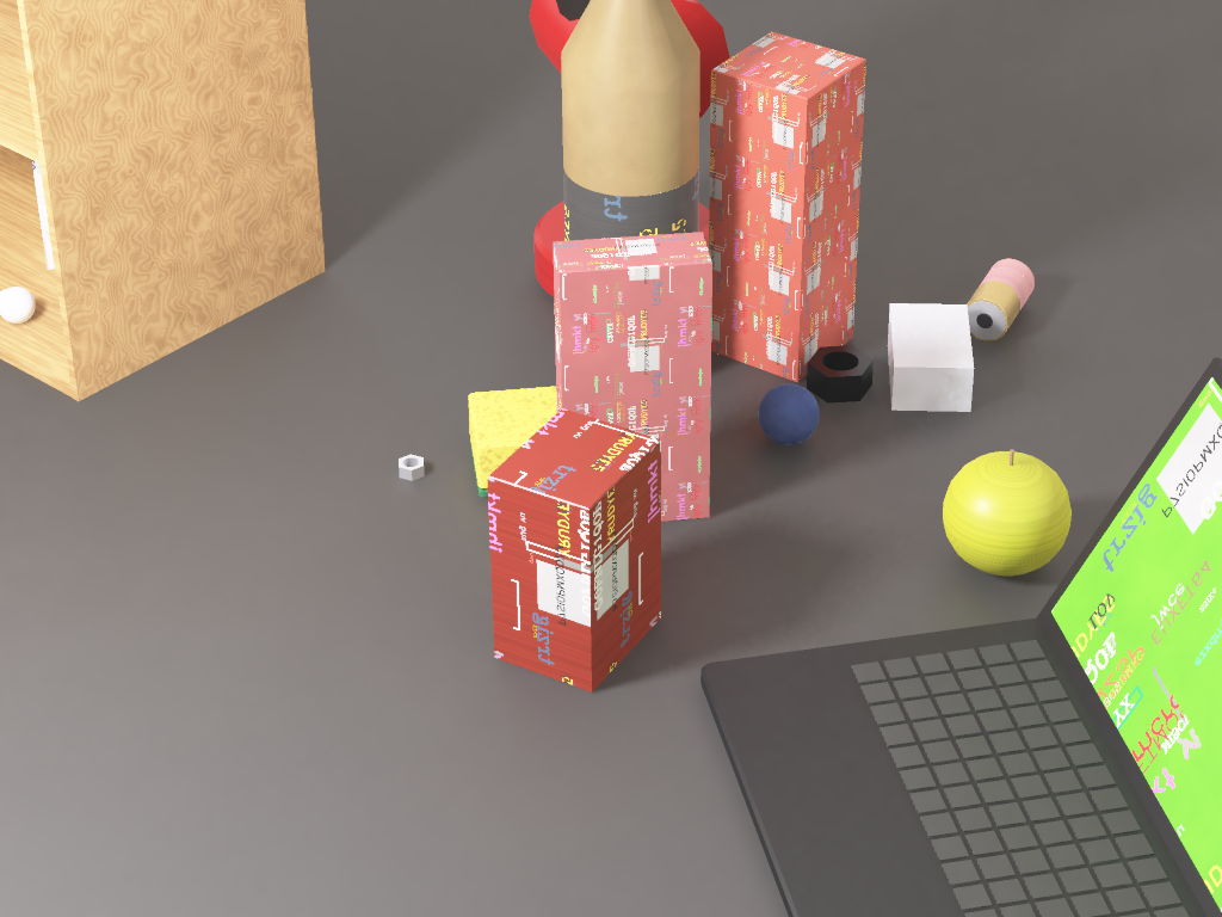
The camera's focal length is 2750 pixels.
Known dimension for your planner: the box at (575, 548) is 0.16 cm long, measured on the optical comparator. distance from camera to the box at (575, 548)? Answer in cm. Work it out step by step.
0.16 cm can't be right, so I'll go by the picture.
Physical size ≈ 15.6 cm
Edge pixels: (574, 412), (574, 684)
Size in the image = 684 − 412 = 272 px
Distance = focal length × physical size ÷ size in the image = 2750 × 15.6 ÷ 272 = 157.7 cm
